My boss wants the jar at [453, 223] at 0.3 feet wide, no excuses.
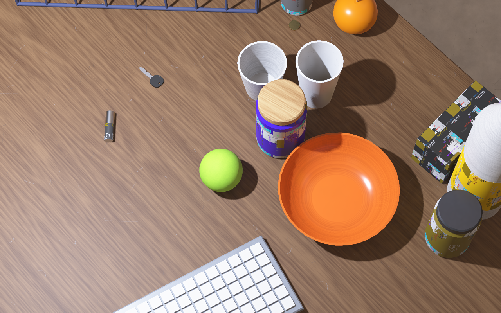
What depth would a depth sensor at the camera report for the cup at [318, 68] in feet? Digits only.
5.6

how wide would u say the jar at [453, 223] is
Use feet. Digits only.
0.2

